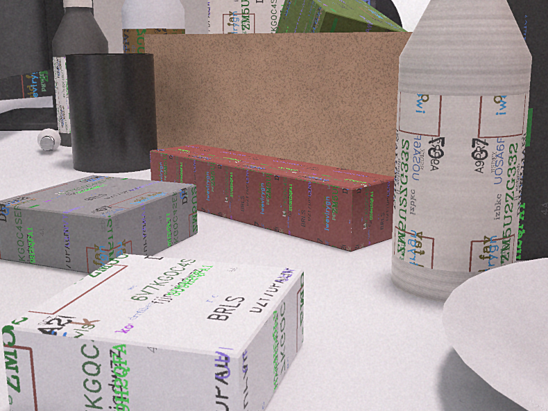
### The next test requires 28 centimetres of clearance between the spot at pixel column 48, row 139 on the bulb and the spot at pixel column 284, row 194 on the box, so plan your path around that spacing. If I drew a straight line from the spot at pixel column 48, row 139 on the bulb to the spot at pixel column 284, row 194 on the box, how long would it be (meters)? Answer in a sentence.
The vector from the spot at pixel column 48, row 139 on the bulb to the spot at pixel column 284, row 194 on the box has a length of 0.381m.

